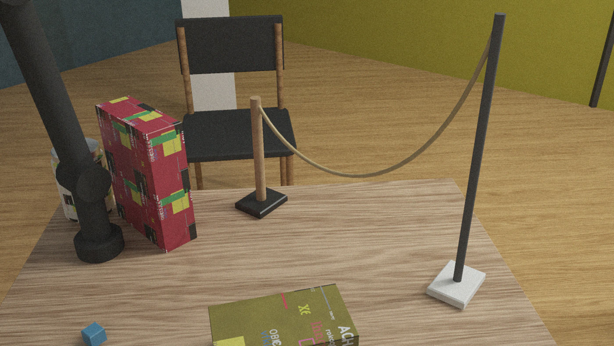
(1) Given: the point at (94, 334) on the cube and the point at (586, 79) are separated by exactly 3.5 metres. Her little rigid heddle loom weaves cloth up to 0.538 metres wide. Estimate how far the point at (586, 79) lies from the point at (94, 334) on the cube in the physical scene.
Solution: 3.5 metres
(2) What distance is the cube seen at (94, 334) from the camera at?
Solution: 0.725 metres
